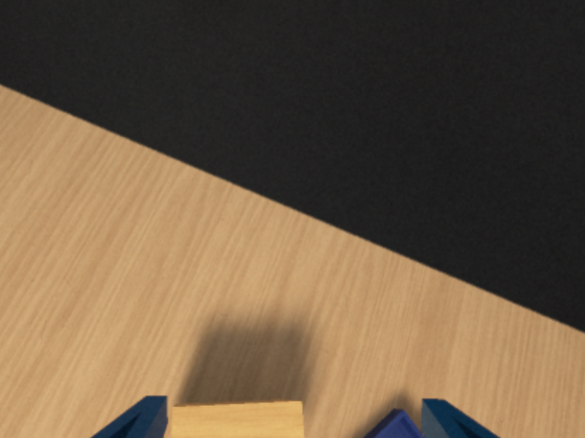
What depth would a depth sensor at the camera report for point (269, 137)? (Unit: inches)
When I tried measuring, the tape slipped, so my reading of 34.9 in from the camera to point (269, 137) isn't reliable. 51.1 in
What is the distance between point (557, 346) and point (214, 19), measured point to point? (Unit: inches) 52.2 in
